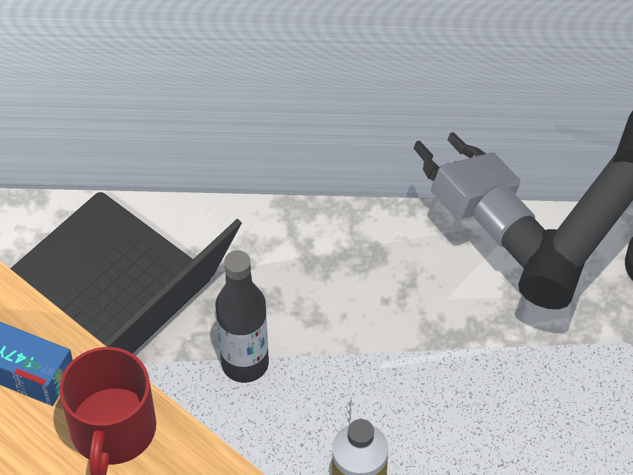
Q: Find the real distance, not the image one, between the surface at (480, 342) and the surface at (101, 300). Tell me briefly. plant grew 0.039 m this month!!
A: Roughly 0.49 m.
